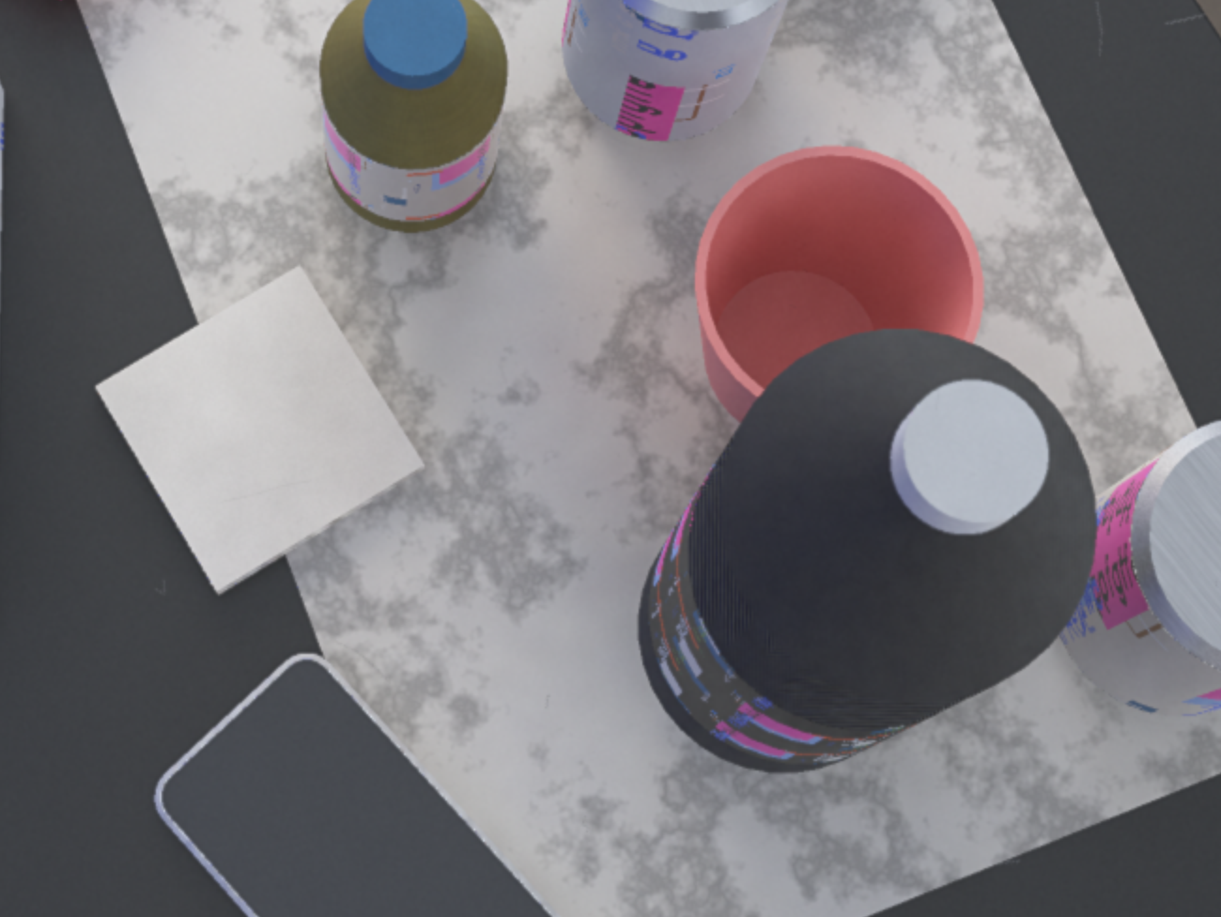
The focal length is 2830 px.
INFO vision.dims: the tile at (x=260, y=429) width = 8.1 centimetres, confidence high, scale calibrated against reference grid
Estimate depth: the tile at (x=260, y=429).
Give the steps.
Physical span = 8.1 cm (from the question)
Opposite edges: (157, 490), (362, 367)
Span in the image = √((362 - 157)² + (490 - 367)²) = 239 px
Distance = focal length · physical span / span in the image = 2830 · 8.1 / 239 = 95.9 cm
